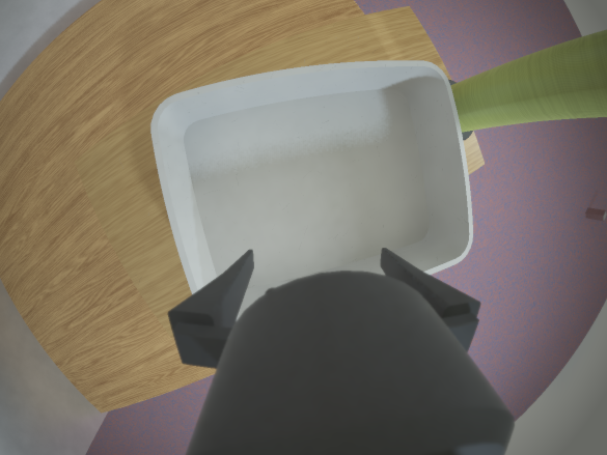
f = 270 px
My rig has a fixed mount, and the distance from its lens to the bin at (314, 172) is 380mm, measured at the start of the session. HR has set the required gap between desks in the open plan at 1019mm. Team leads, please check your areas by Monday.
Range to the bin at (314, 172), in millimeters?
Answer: 380mm
